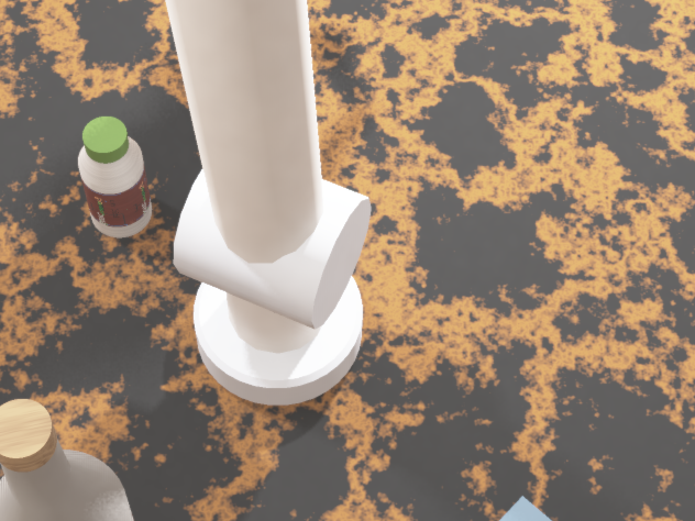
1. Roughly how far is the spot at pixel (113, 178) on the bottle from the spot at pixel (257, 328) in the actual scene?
It's about 150 millimetres.
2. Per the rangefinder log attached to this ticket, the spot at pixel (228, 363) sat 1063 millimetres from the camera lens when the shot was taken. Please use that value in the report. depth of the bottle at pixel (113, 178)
It's 1088 millimetres away.
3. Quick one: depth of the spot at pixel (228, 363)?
It's 1063 millimetres, as stated.
